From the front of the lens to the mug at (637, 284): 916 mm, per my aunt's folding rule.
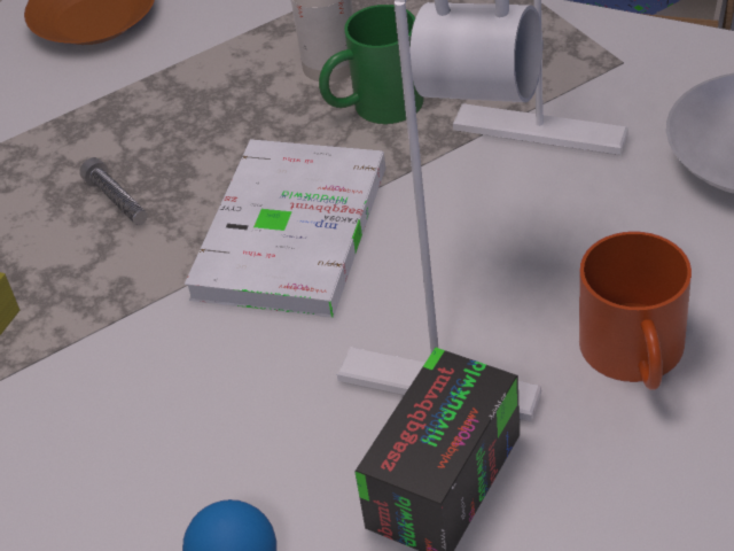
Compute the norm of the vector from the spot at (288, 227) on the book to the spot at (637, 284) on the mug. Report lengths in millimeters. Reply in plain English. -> Measured in 3D, the distance from the spot at (288, 227) on the book to the spot at (637, 284) on the mug is 250 mm.
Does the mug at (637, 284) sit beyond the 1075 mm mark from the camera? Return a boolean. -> false
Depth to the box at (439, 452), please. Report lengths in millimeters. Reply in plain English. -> The camera sees the box at (439, 452) at a depth of 790 mm.
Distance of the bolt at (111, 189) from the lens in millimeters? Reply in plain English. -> The depth at the bolt at (111, 189) is 1043 mm.
